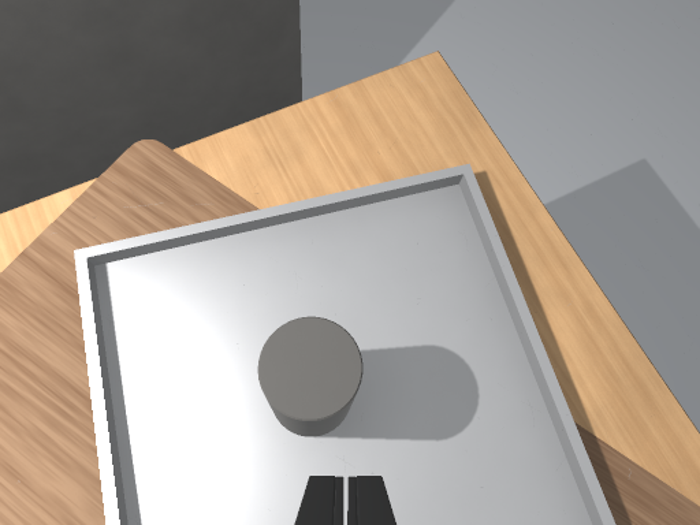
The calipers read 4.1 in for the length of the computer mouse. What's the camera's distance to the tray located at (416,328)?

about 13.4 in

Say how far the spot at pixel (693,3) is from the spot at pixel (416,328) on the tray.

about 54 in

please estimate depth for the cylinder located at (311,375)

about 9.8 in

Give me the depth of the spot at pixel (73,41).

about 23.7 in

